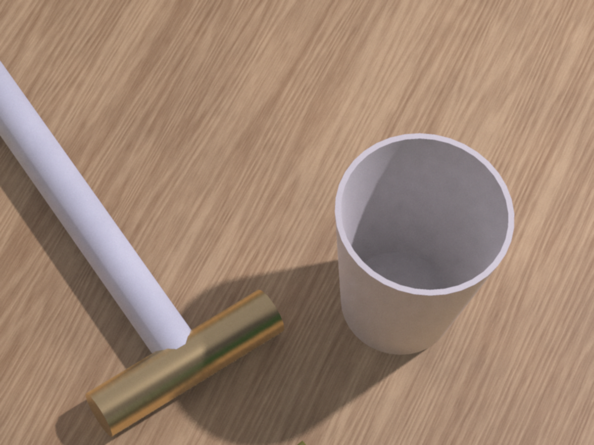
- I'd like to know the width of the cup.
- 8.8 cm
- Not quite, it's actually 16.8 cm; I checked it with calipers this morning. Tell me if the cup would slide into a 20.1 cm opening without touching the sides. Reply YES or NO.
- YES
